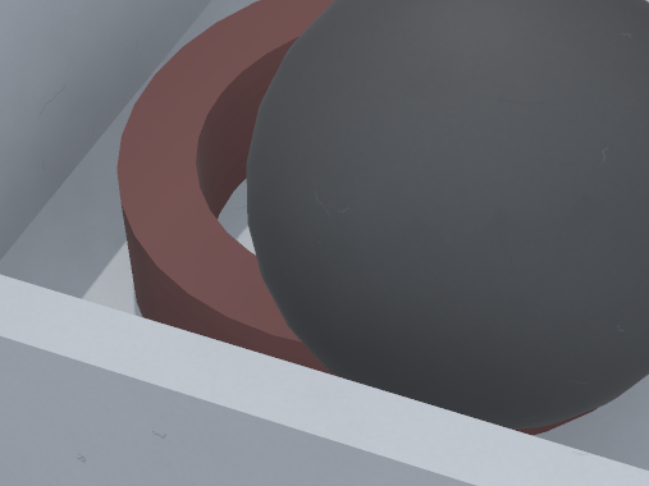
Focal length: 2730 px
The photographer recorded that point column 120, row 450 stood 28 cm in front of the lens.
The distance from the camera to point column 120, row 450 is 28 cm.
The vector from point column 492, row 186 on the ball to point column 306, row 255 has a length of 2 cm.
